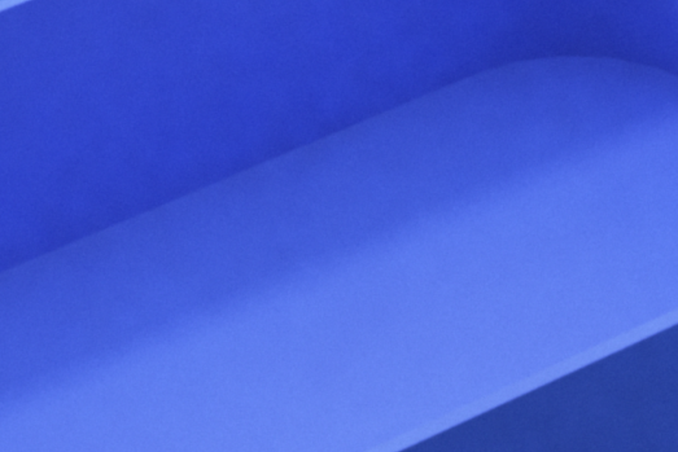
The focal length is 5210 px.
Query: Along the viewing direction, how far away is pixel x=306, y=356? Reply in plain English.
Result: Somewhere near 1126mm.
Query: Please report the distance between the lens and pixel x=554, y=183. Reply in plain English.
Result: Approximately 1183mm.
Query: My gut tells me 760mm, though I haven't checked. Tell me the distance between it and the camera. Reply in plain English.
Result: The camera is 1183mm from pixel x=554, y=183.
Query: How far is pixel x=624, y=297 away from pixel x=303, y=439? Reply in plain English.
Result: My estimate is 87mm.
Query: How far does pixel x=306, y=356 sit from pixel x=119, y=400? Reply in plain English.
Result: ~43mm
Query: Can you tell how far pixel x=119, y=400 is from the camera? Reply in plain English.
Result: Depth: 1114mm.
